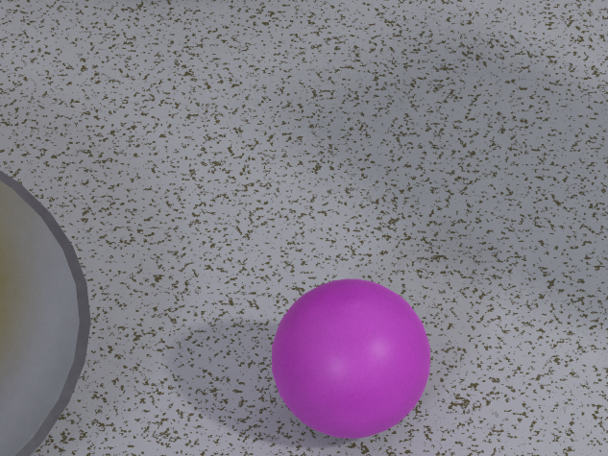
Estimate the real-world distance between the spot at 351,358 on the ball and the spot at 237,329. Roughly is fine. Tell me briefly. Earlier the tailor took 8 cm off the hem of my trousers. Straight line: 7 cm.
